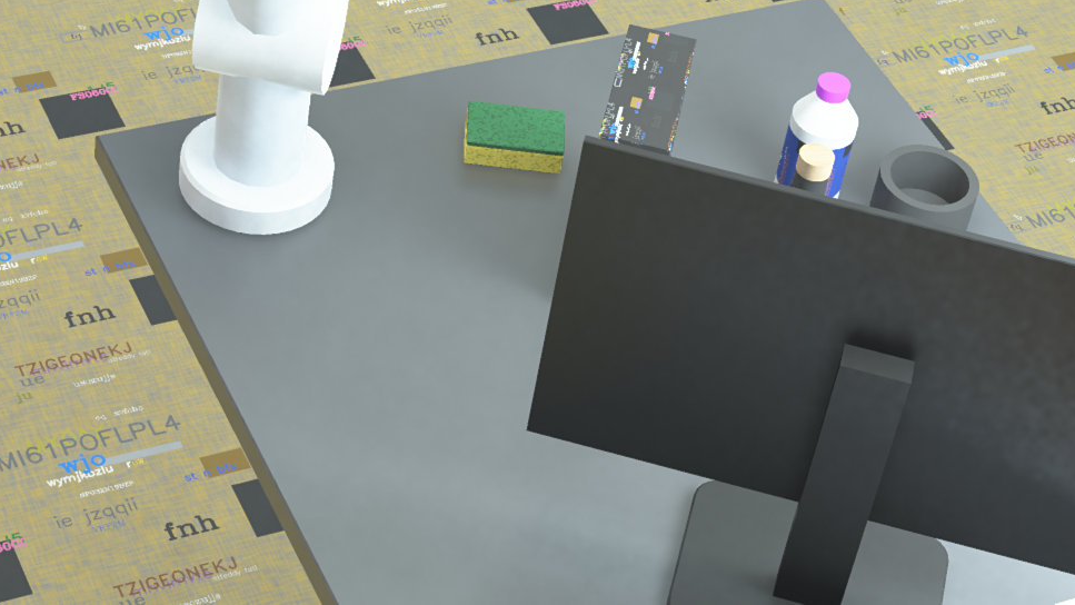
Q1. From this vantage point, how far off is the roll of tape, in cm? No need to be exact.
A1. roughly 283 cm

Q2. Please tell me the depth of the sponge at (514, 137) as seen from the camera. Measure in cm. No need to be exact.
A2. roughly 278 cm

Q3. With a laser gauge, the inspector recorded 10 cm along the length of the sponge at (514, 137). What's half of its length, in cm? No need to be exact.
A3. 5 cm

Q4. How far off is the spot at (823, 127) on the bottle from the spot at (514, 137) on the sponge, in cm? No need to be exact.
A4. roughly 31 cm

